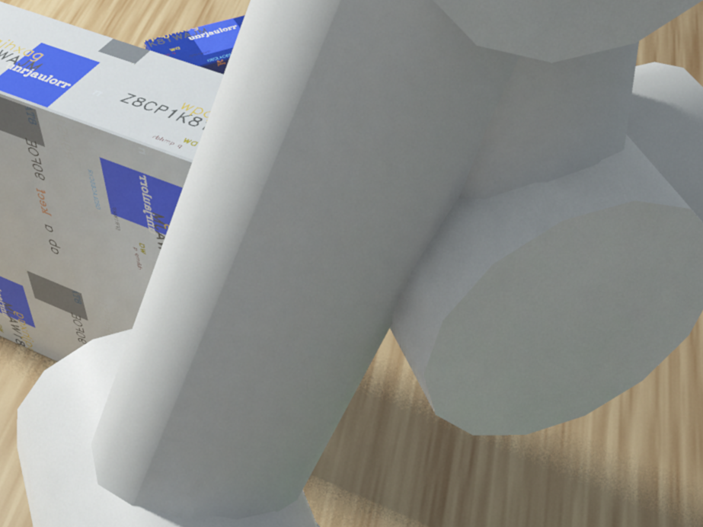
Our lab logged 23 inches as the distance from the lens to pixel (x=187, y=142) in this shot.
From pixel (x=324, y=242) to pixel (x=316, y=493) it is 13.9 inches.
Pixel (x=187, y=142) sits 23 inches from the camera.
